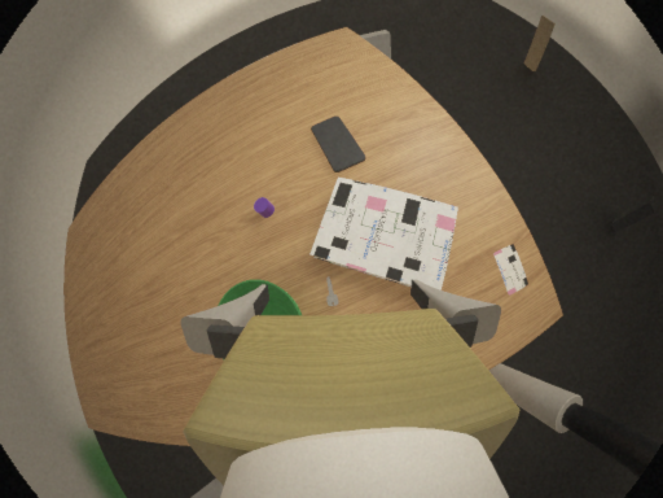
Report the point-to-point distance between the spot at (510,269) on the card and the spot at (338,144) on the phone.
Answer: roughly 43.4 centimetres
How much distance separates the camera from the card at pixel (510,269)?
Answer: roughly 35.9 centimetres
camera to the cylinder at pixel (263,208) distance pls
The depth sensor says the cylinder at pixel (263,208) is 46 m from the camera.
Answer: That 46 m doesn't fit this picture. I'd estimate 45.5 centimetres.
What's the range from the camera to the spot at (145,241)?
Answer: roughly 55.9 centimetres
